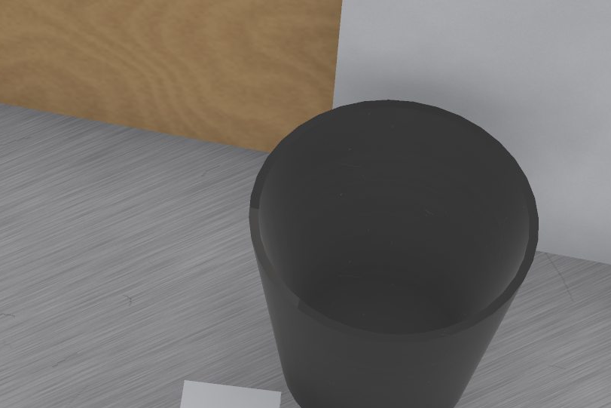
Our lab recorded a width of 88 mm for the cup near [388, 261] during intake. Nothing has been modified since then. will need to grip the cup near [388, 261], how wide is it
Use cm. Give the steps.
Real size ≈ 8.8 cm (given)
No estimate is needed, so the answer is 8.8 cm.
